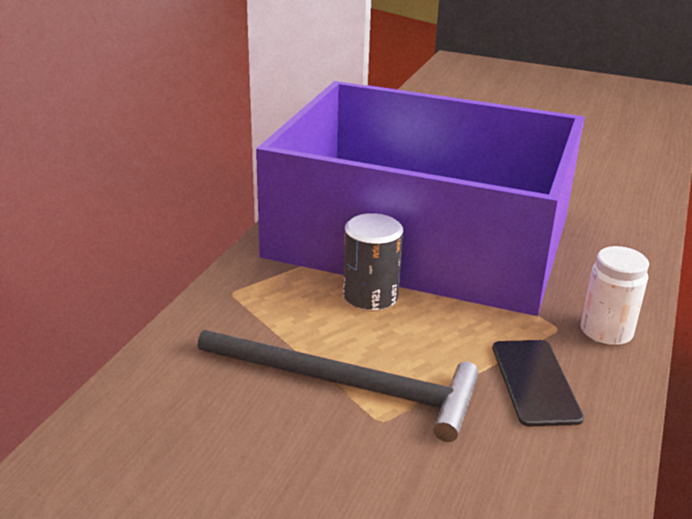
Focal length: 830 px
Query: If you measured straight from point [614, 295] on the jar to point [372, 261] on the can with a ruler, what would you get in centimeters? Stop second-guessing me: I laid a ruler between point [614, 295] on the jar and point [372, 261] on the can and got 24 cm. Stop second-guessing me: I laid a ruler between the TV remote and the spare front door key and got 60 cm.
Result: Straight line: 24 cm.
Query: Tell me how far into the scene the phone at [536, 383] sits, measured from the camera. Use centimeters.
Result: Depth: 78 cm.
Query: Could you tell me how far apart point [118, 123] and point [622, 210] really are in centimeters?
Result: Straight line: 218.4 cm.
